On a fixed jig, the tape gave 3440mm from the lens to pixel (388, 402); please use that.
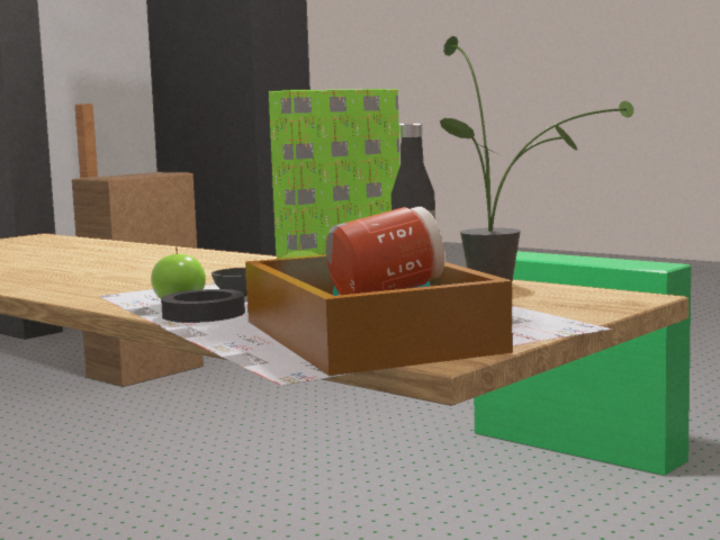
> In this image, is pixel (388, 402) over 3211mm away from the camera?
yes
